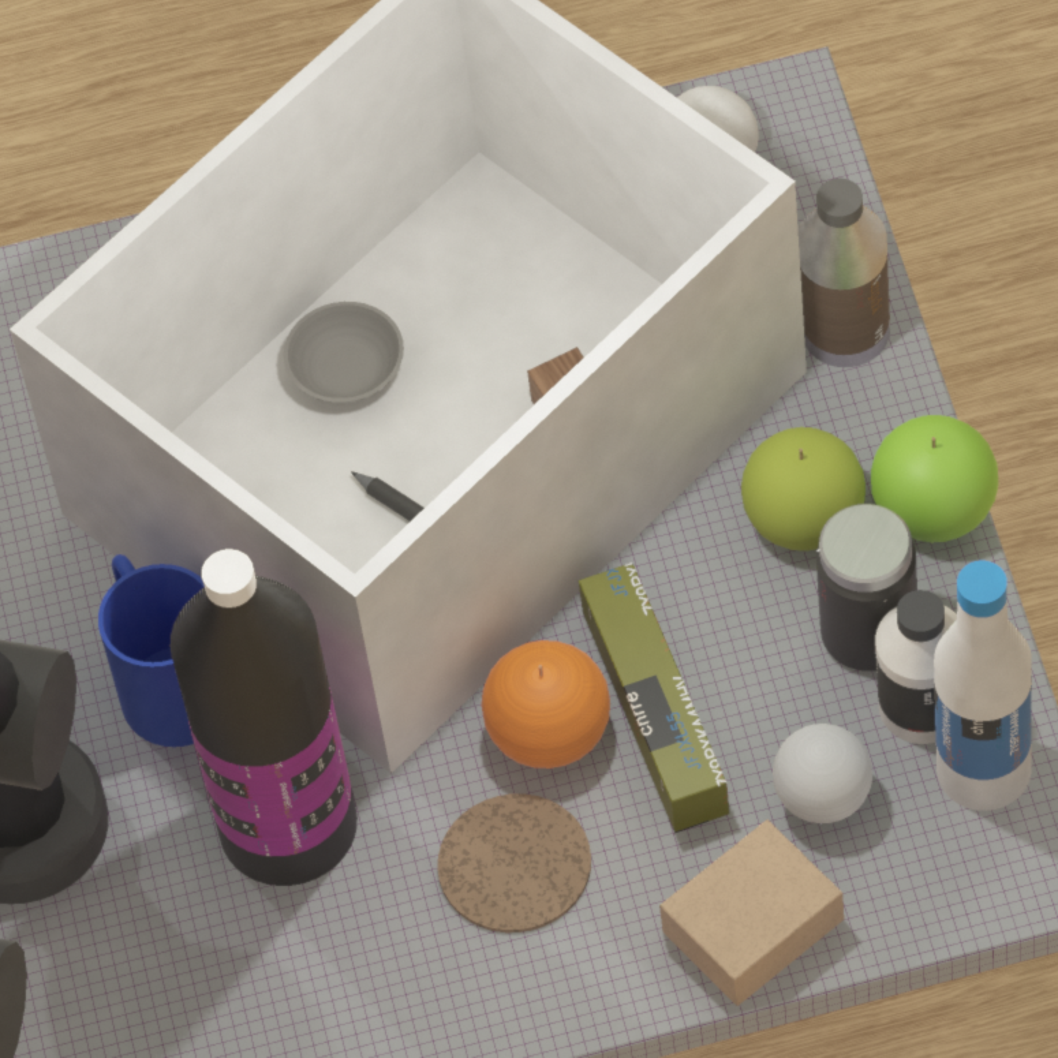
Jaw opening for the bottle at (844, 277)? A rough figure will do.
The bottle at (844, 277): about 6 cm.
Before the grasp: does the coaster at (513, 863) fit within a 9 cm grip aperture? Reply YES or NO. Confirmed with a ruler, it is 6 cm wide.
YES
